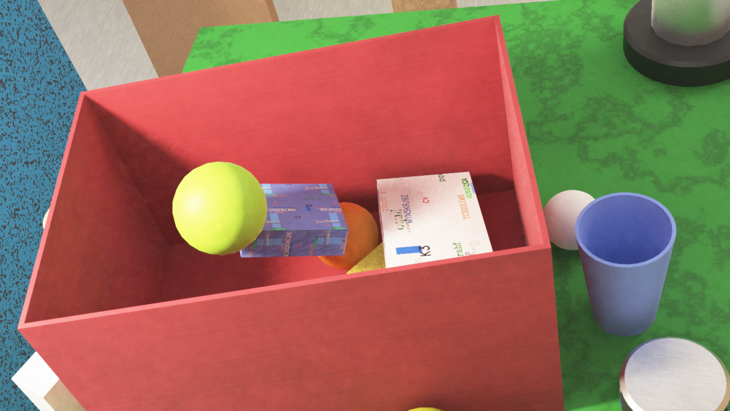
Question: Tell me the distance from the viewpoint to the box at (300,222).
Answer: 81.2 centimetres, roughly.

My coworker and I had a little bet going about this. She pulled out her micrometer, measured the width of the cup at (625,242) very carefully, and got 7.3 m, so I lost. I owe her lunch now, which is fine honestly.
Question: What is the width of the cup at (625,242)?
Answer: That 7.3 m doesn't fit this picture. I'd estimate 7.3 centimetres.

